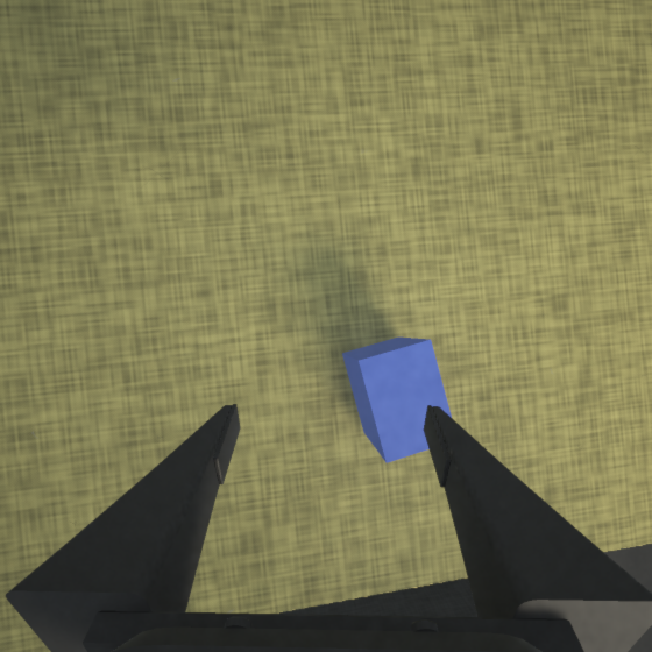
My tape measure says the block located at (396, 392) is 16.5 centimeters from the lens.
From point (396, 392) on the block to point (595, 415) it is 15.5 centimeters.
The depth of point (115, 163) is 19.8 centimeters.
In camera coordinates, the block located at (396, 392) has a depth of 16.5 centimeters.
